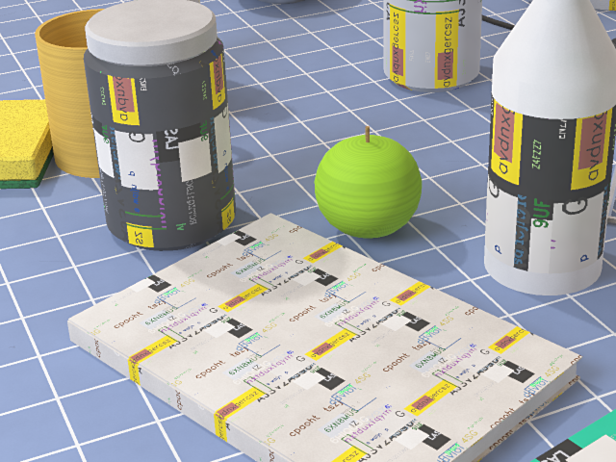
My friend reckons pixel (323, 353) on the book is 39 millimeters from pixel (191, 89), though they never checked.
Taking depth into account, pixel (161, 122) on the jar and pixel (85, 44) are 195 millimeters apart.
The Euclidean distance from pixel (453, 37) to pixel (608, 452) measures 445 millimeters.
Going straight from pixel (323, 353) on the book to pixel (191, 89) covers 179 millimeters.
